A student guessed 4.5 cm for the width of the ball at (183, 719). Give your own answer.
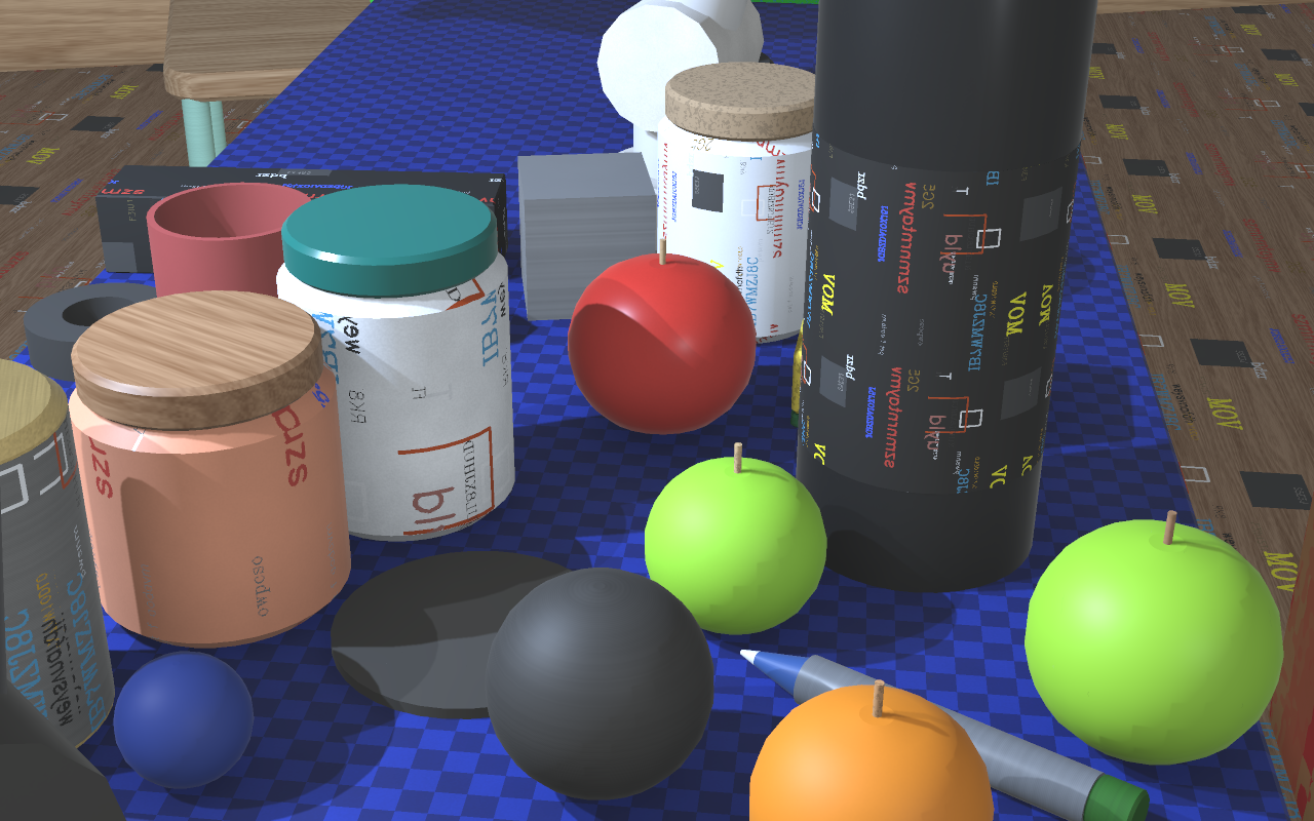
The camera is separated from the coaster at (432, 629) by 59.1 cm.
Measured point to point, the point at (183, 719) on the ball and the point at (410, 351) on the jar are 15.9 cm apart.
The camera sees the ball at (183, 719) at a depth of 50.1 cm.
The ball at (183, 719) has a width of 3.9 cm.
